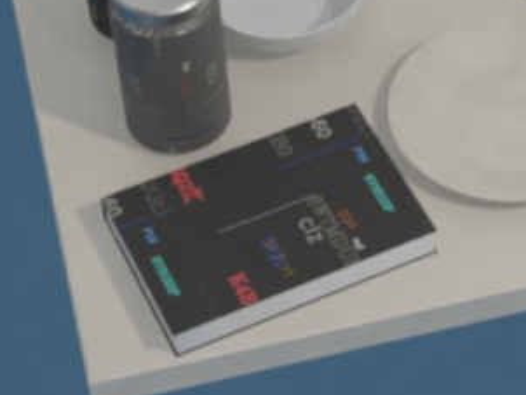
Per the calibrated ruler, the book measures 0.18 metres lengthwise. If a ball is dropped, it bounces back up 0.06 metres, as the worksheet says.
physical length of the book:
0.18 metres
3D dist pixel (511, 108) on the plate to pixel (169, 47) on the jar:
0.24 metres
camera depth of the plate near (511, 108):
1.56 metres
